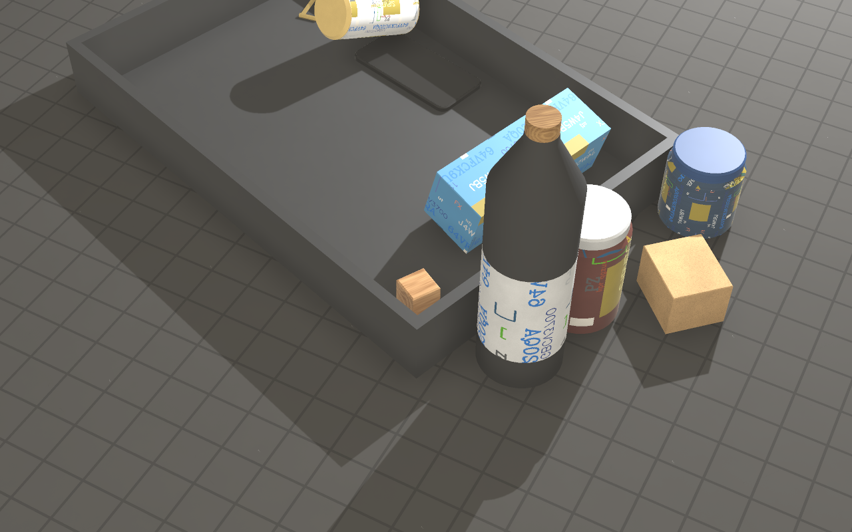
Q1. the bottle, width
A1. 0.086 metres

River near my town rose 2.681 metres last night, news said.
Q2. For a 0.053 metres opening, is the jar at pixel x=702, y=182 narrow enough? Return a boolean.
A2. False

